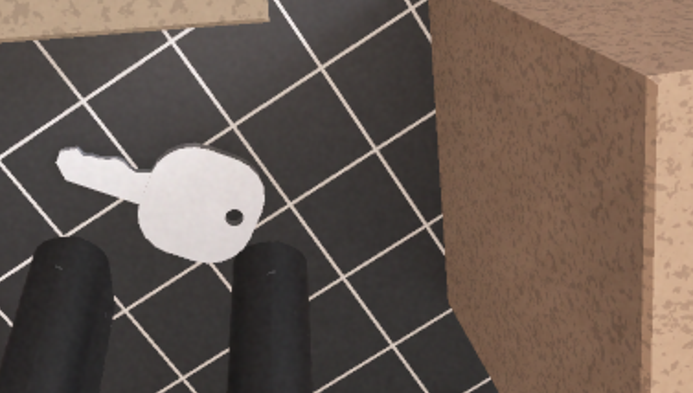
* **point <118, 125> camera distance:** 164 mm
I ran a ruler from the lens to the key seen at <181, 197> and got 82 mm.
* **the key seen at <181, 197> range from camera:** 82 mm
